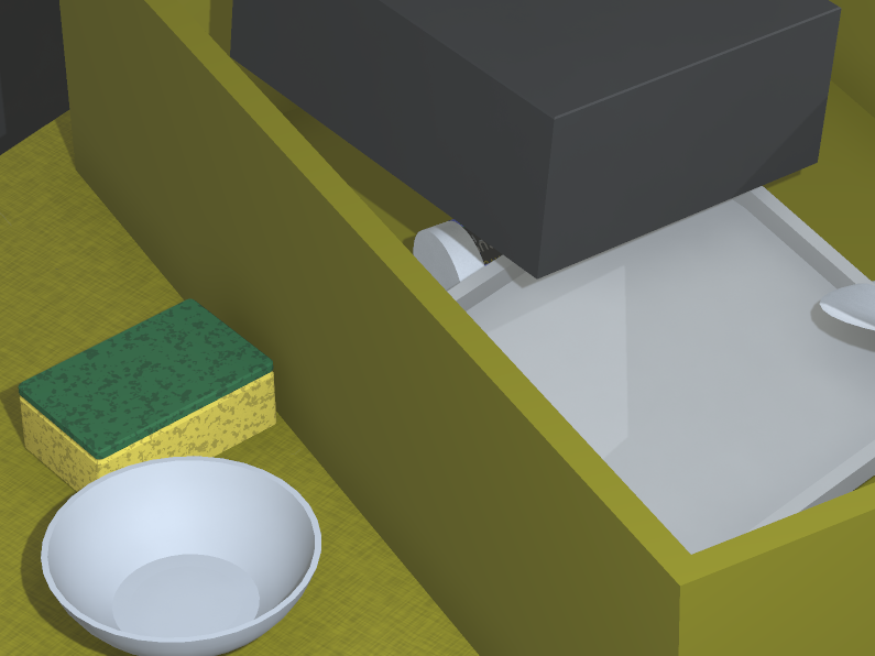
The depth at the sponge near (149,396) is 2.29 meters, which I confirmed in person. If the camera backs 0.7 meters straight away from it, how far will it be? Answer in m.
2.99
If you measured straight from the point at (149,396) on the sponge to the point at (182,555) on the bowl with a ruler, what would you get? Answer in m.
0.11
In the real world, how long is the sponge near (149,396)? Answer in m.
0.15
